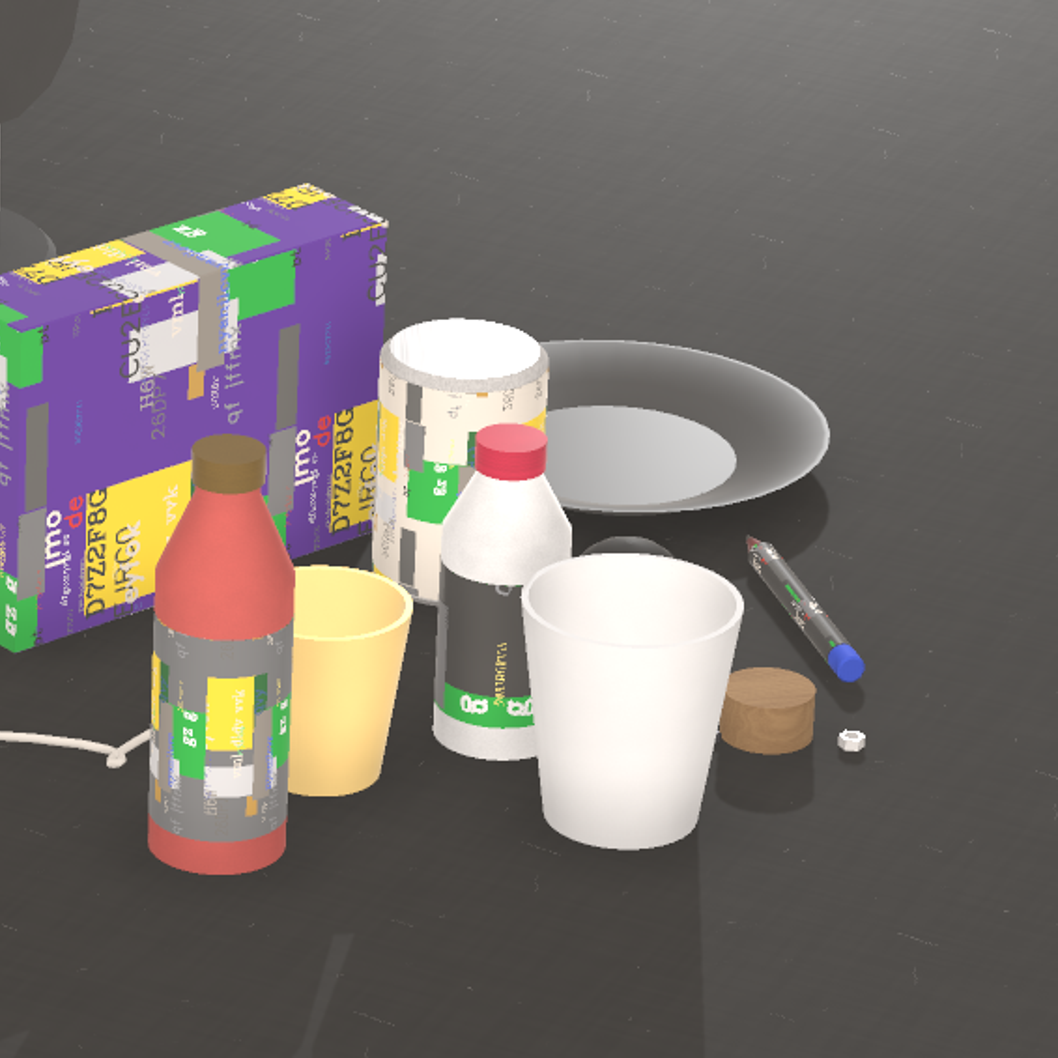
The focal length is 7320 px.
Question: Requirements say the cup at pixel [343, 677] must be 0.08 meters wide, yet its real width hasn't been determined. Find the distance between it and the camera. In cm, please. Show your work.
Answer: True size ~ 4.5 cm
Endpoints: (291, 680), (396, 683)
Apparent size = sqrt((396 - 291)**2 + (683 - 680)**2) = 105 px
Depth = focal length * true size / apparent size = 7320 * 4.5 / 105 = 313.7 cm
